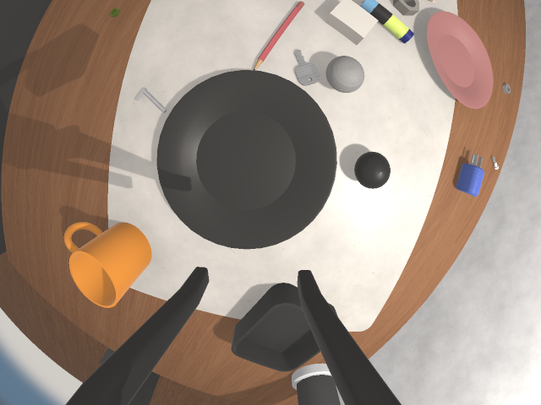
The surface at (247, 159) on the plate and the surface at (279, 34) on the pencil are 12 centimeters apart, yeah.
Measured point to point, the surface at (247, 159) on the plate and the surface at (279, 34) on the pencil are 12 centimeters apart.
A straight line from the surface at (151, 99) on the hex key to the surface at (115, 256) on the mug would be 14.8 centimeters long.
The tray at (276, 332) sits 25.1 centimeters from the camera.
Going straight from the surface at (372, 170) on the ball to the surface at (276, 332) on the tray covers 22 centimeters.
